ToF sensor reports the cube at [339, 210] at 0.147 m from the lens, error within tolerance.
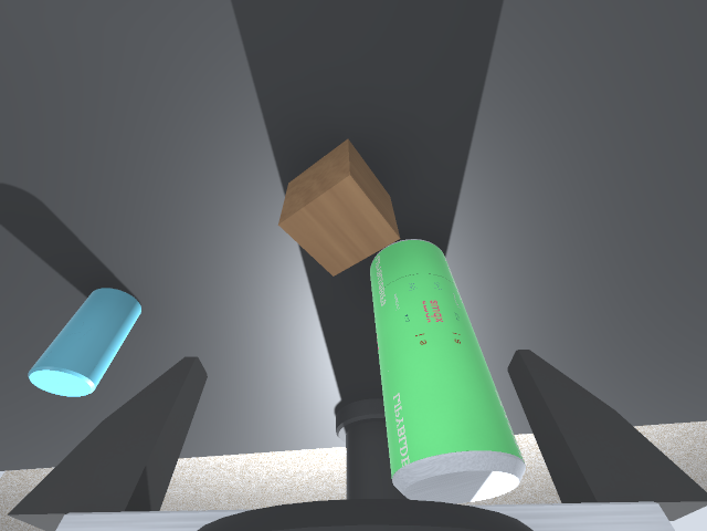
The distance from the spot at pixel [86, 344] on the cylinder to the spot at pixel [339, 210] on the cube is 0.183 m.
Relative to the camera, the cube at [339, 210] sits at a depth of 0.147 m.
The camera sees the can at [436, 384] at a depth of 0.133 m.
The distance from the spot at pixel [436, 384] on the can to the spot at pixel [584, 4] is 0.17 m.
